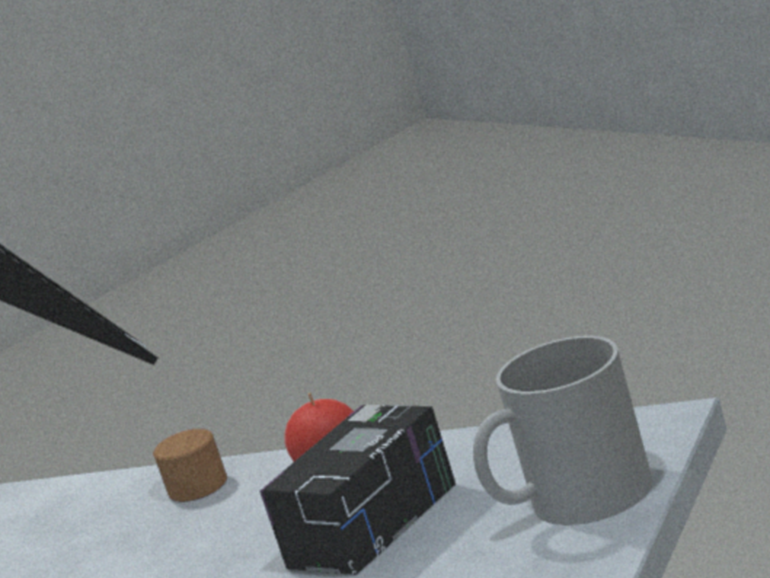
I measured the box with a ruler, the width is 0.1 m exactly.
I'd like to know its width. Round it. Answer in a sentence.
Edge to edge, the box spans 0.1 m.

